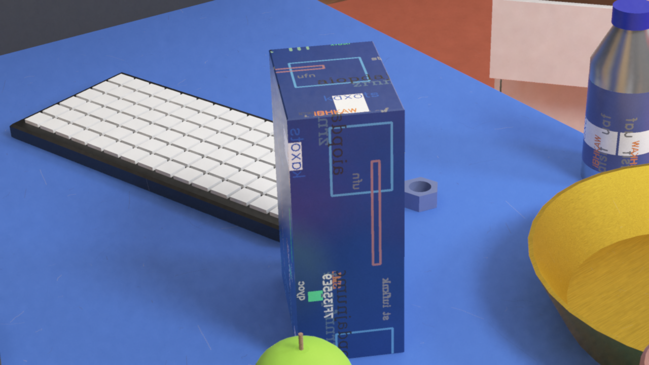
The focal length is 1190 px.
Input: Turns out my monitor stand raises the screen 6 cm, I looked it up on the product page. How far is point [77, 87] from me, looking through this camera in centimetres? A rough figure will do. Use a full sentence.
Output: The distance from the camera to point [77, 87] is 109 cm.
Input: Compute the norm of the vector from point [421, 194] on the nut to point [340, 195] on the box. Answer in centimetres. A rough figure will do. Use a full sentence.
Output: The Euclidean distance from point [421, 194] on the nut to point [340, 195] on the box measures 21 cm.
